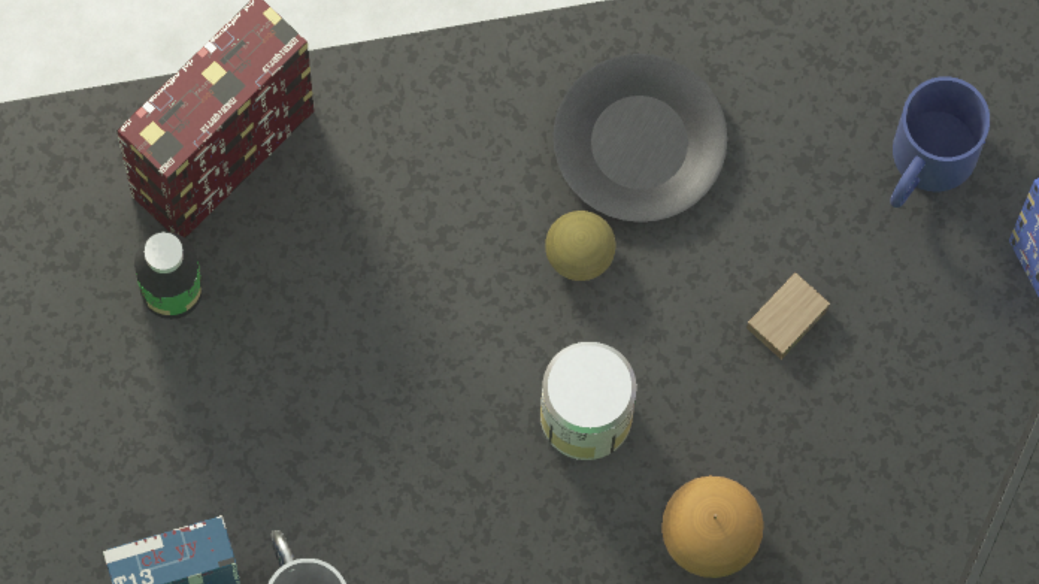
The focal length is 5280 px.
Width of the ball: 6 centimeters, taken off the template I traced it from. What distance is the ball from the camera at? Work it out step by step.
Actual size = 6.0 cm (given)
Edges: (545, 245), (614, 245)
Size in pixels = 614 - 545 = 69 px
Distance = focal length * actual size / size in pixels = 5280 * 6.0 / 69 = 459.1 cm
